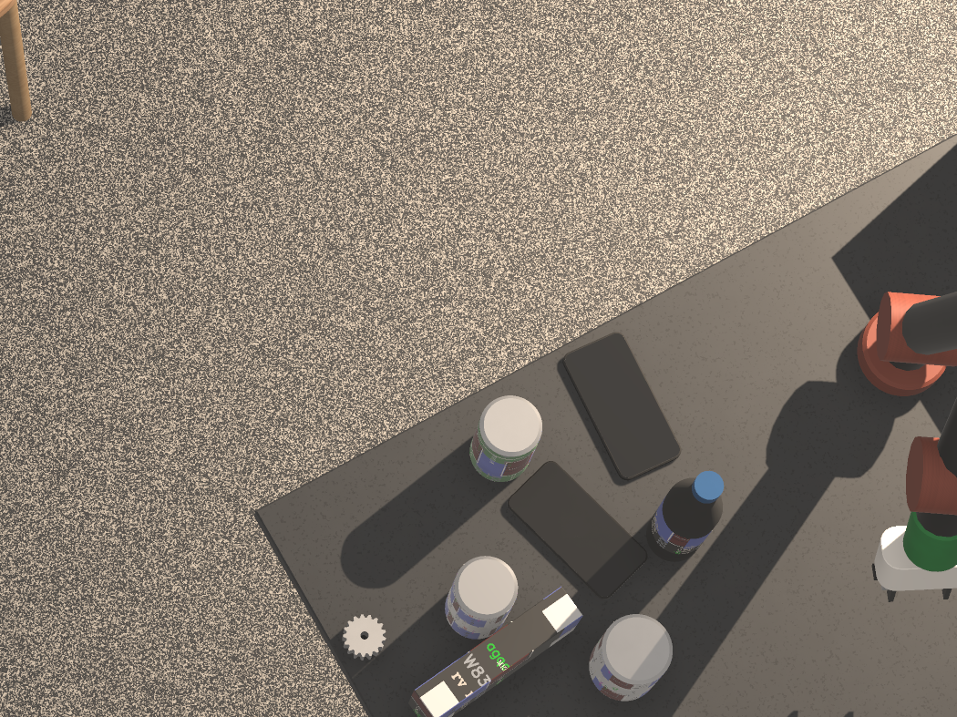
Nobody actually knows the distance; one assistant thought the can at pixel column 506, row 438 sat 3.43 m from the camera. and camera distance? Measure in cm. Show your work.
Real span ≈ 6.4 cm
Endpoints: (477, 427), (534, 450)
Apparent span = √((534 − 477)² + (450 − 427)²) = 61 px
Focal length ≈ 3060 px
Depth = focal length × real span / apparent span = 3060 × 6.4 / 61 = 321.0 cm
